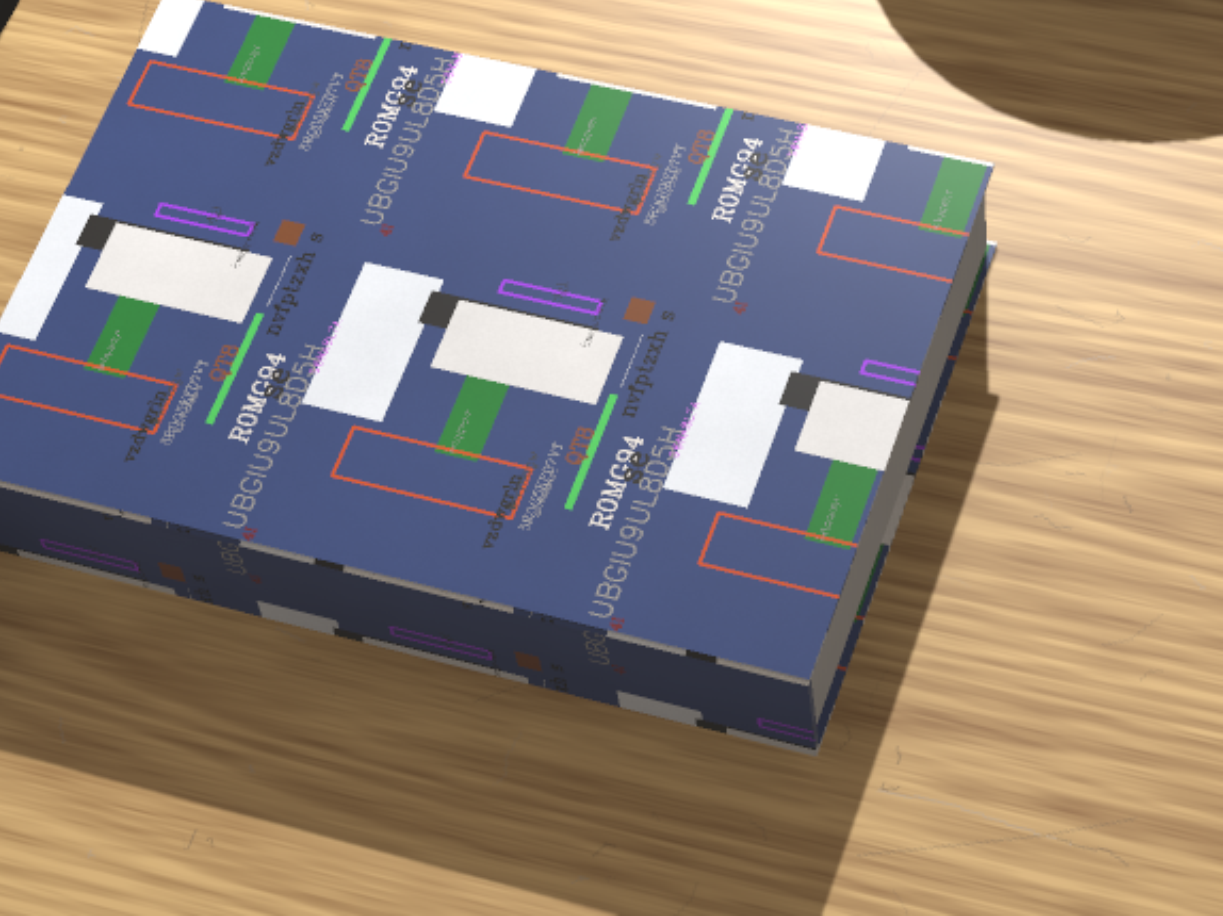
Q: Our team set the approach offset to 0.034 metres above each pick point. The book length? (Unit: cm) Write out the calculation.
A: Depth: about 89.4 cm
Opposite edges: (40, 243), (918, 463)
Apparent span = sqrt((918 - 40)^2 + (463 - 243)^2) = 905 px
Focal length: about 4030 px
Physical span = depth * apparent span / focal length = 89.4 * 905 / 4030 = 20.1 cm
